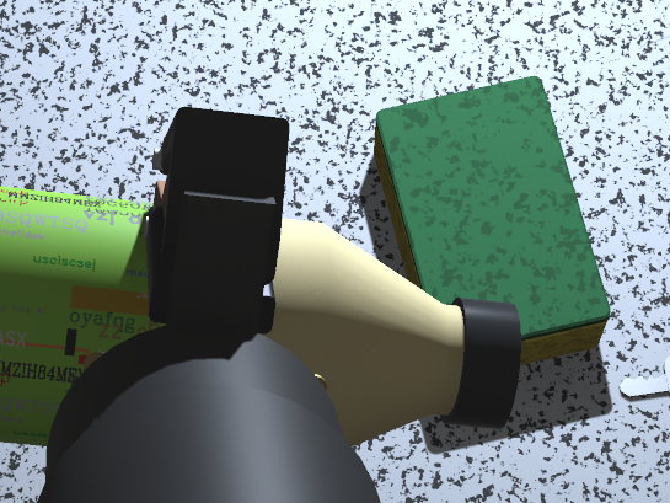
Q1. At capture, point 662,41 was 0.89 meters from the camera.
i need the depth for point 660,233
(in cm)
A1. 86.2 cm

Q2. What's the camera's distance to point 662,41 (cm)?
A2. 89 cm

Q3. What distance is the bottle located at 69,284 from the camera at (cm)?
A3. 46.9 cm

